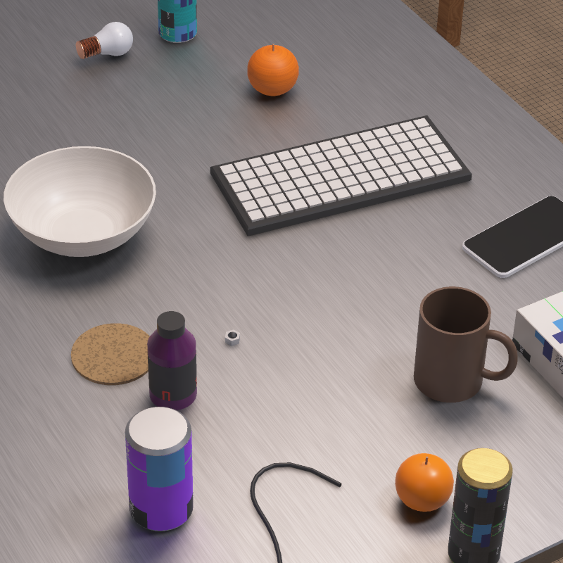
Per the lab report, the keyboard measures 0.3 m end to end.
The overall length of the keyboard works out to 0.3 m.
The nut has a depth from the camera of 2.1 m.
